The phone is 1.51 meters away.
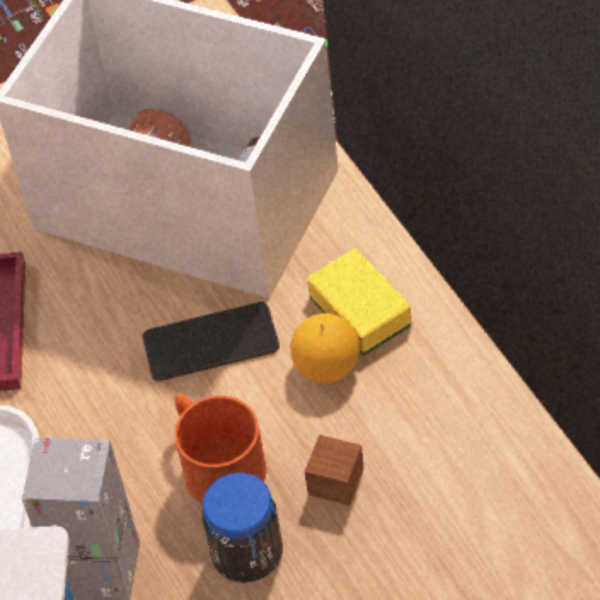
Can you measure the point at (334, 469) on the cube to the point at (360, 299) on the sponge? approx. 0.16 meters
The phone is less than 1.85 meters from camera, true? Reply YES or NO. YES
